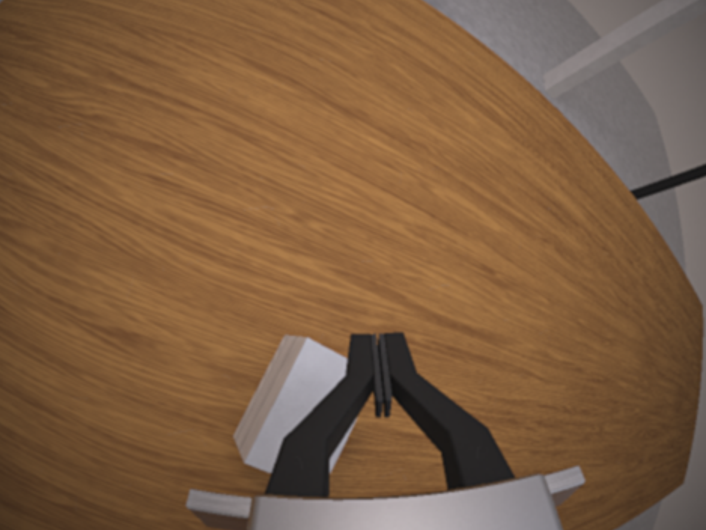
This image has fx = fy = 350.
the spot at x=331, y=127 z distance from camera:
26.7 centimetres
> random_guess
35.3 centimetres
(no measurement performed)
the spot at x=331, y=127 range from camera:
26.7 centimetres
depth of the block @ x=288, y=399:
17.3 centimetres
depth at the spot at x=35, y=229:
16.1 centimetres
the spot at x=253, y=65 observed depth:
24.6 centimetres
